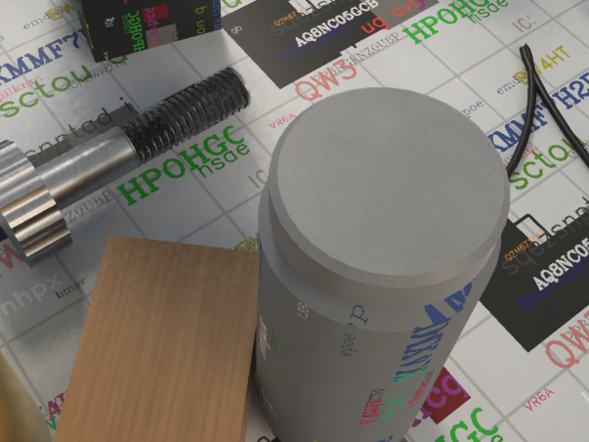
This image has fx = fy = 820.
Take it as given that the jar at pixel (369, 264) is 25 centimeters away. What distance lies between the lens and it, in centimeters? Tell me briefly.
It's 25cm away.
